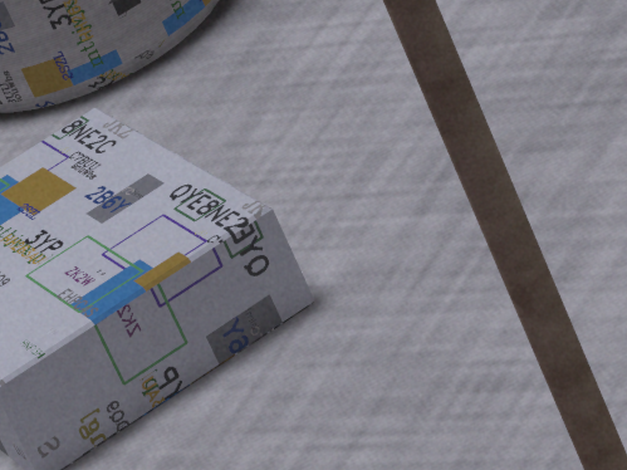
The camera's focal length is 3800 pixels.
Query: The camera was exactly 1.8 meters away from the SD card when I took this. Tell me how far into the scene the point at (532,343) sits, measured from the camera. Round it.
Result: 0.53 meters
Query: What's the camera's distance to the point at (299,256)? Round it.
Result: 0.78 meters
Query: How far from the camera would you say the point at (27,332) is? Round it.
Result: 0.74 meters
